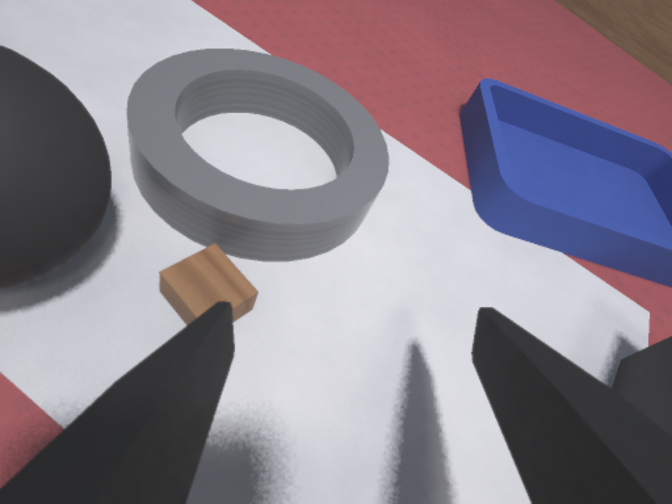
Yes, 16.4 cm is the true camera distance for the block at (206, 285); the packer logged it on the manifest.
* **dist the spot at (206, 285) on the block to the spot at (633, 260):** 27.1 cm.
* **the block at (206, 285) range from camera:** 16.4 cm.
